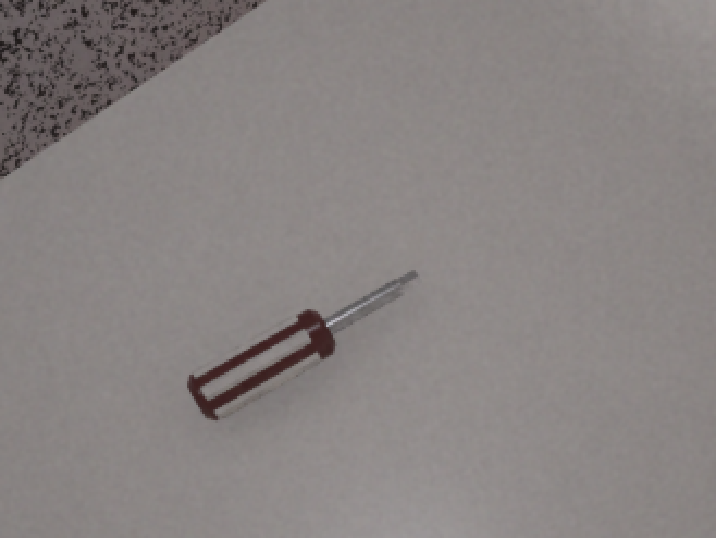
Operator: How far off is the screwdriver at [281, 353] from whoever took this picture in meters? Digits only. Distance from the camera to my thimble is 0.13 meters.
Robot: 0.334
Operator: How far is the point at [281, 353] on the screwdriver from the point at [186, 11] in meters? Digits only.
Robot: 0.608
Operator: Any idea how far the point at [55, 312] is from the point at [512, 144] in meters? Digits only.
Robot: 0.255
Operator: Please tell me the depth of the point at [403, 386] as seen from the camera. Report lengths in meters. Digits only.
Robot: 0.346
